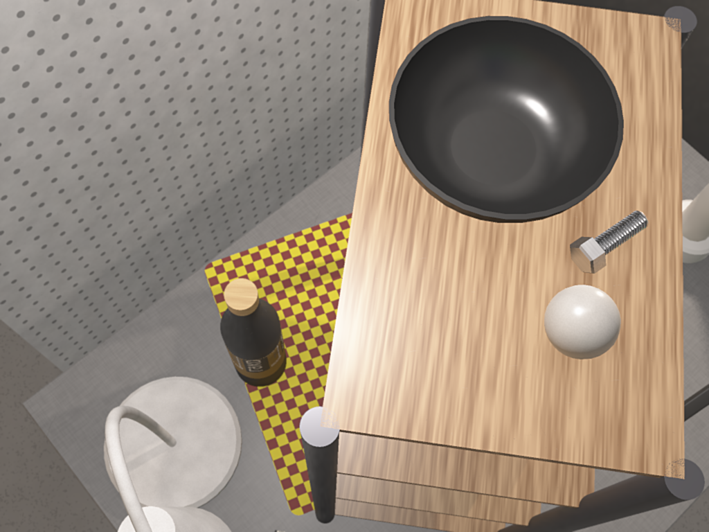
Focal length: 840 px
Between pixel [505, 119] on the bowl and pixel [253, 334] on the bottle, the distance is 38.1 cm.
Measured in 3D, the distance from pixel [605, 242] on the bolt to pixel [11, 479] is 161.7 cm.
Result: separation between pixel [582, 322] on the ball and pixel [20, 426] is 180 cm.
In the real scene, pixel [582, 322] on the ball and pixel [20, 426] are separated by 180 cm, point to point.
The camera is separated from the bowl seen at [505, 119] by 56.3 cm.
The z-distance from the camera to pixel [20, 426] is 197.9 cm.
